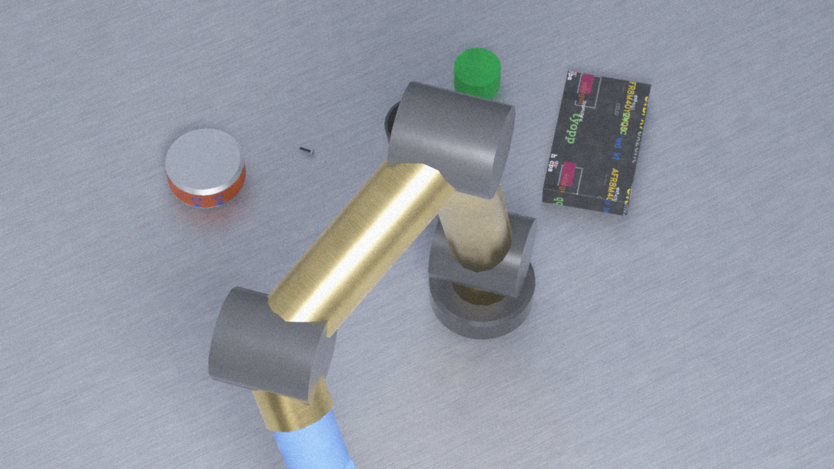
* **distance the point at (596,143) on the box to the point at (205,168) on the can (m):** 0.42
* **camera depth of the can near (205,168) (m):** 2.66
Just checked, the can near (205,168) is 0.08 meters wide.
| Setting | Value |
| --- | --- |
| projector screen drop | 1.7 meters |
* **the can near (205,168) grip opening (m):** 0.08
